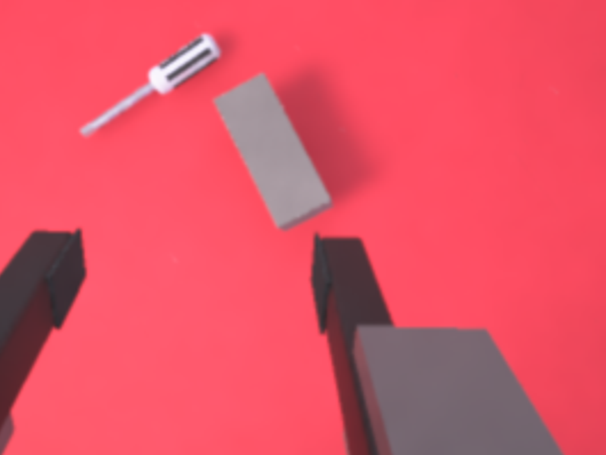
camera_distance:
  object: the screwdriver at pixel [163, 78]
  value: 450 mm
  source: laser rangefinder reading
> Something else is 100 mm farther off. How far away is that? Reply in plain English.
That comes to 550 mm.
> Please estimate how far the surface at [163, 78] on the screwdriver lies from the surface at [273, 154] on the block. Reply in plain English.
The segment joining the surface at [163, 78] on the screwdriver and the surface at [273, 154] on the block has a length of 129 mm.
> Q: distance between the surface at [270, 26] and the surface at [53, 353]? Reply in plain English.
The segment joining the surface at [270, 26] and the surface at [53, 353] has a length of 350 mm.
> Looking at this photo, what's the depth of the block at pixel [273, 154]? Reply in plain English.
In camera coordinates, the block at pixel [273, 154] has a depth of 408 mm.
